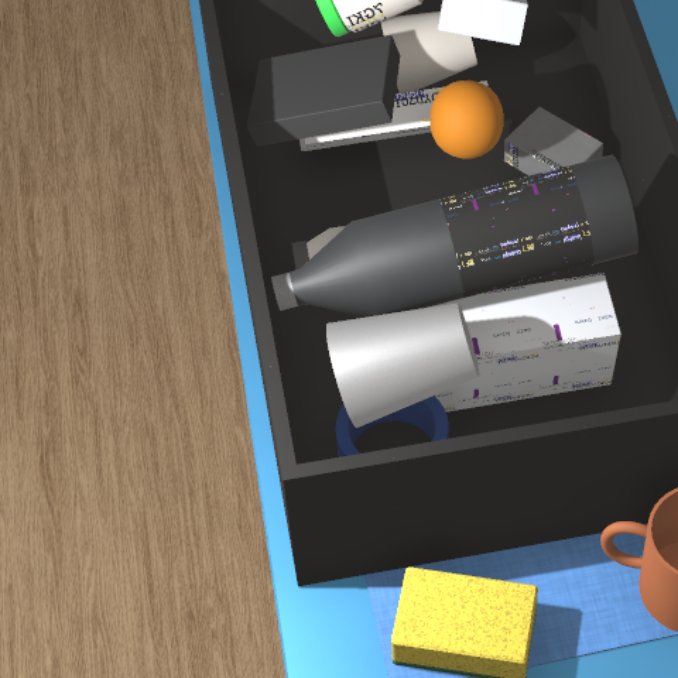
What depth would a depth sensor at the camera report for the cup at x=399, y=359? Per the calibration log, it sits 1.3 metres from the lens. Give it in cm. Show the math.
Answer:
Distance from the camera ≈ 130.0 cm, as given
Answer: 130.0 cm
